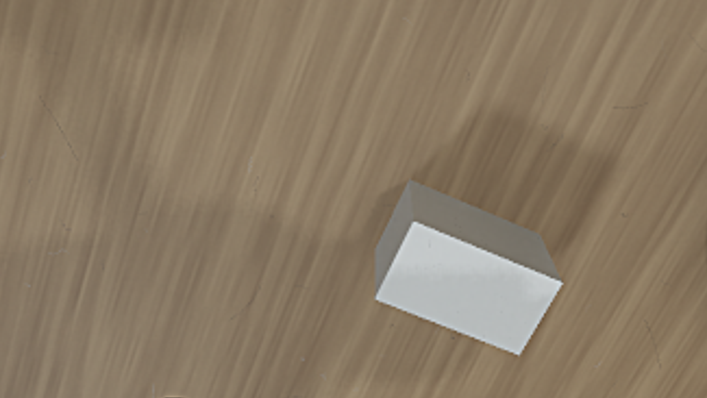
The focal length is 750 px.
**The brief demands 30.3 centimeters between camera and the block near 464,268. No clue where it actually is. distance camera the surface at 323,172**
~21.5 centimeters

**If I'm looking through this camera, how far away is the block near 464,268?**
~19.1 centimeters

